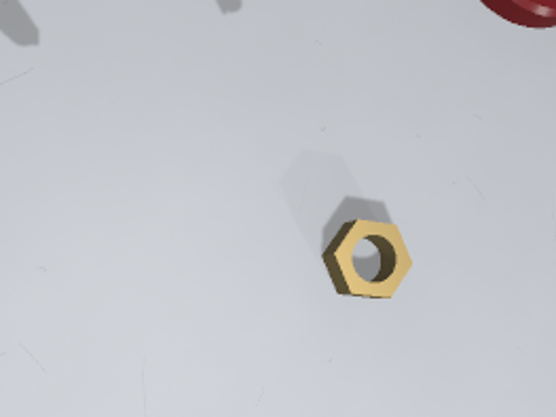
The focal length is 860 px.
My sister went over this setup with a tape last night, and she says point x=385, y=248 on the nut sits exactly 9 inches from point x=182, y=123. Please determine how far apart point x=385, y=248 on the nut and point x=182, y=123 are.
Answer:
9 inches, going by the figure you gave.
